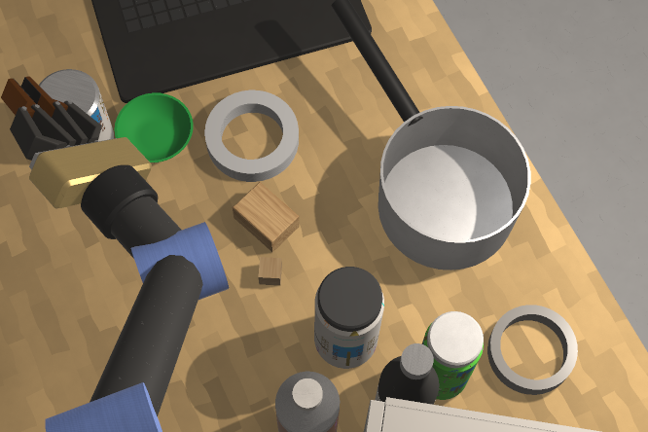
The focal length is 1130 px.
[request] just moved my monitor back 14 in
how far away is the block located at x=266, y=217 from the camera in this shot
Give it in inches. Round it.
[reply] 52
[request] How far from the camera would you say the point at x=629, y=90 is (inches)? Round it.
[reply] 95
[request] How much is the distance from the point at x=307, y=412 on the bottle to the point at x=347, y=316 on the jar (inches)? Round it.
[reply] 4
